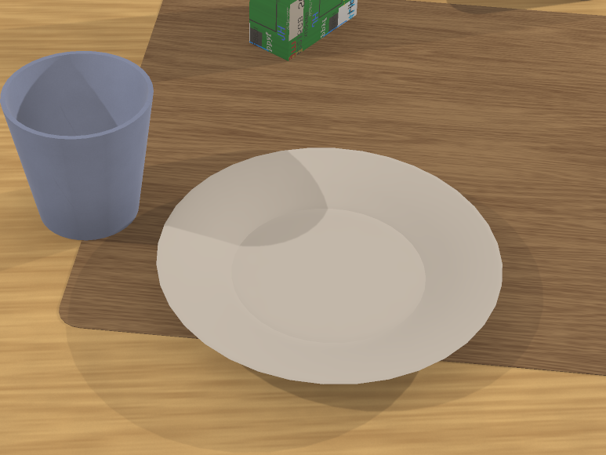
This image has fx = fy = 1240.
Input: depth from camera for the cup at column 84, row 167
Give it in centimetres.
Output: 72.4 centimetres
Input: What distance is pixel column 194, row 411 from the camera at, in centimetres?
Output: 67.5 centimetres
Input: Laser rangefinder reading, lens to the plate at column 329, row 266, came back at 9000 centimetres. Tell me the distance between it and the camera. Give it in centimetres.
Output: I think there's been a mix-up: it looks like 75.8 centimetres, not 9000 centimetres.
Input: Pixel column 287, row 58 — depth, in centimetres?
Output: 92.8 centimetres
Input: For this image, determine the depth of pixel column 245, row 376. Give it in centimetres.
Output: 69.5 centimetres
